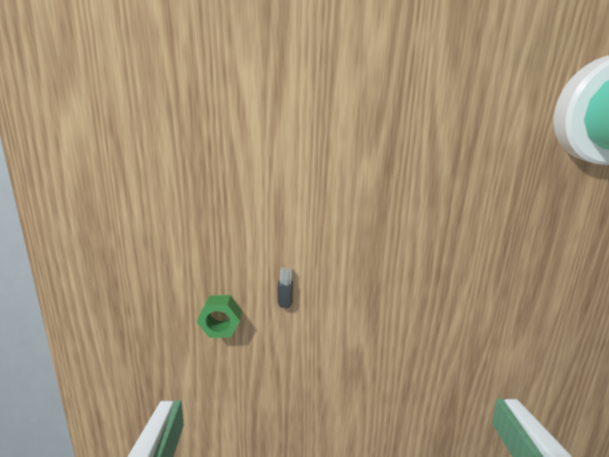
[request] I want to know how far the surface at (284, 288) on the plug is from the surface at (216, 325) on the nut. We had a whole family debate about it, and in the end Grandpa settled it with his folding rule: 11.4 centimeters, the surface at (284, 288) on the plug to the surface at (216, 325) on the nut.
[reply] 11.4 centimeters
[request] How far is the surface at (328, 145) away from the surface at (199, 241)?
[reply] about 21.1 centimeters
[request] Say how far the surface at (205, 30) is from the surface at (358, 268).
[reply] about 34.5 centimeters
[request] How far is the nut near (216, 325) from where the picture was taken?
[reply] about 56.4 centimeters
